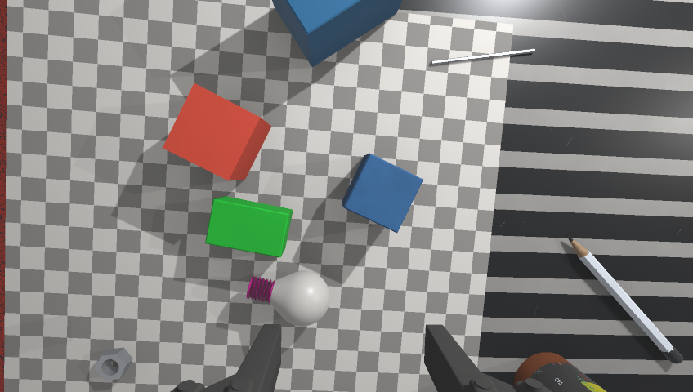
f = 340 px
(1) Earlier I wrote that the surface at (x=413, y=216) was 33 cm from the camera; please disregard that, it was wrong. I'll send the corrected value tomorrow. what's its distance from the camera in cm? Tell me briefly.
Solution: Close to 27.1 centimetres.
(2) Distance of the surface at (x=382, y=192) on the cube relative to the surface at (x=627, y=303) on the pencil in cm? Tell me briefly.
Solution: Estimated: 22.6 centimetres.
